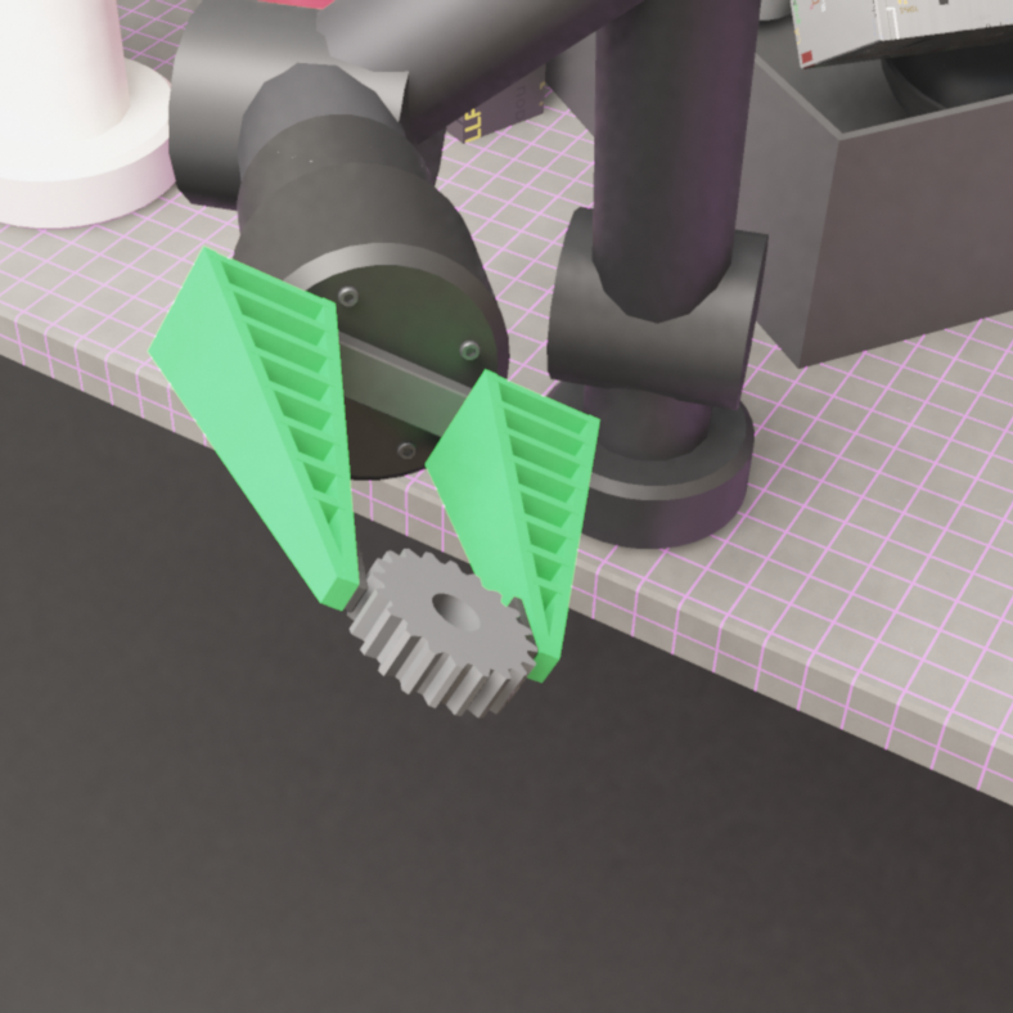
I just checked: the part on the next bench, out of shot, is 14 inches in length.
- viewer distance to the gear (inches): 13.2
